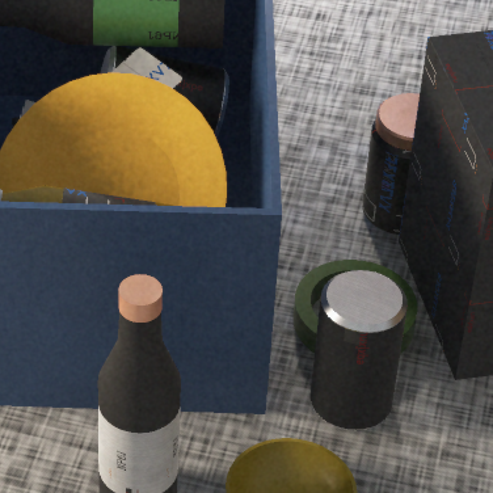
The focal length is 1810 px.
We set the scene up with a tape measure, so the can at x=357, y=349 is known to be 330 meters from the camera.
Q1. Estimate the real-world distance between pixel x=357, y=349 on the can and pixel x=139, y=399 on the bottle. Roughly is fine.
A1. 0.2 meters.

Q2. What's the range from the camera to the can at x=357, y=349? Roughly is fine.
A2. 330 meters can't be right. It looks like about 1.4 meters.

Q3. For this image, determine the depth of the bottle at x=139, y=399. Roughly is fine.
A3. 1.3 meters.

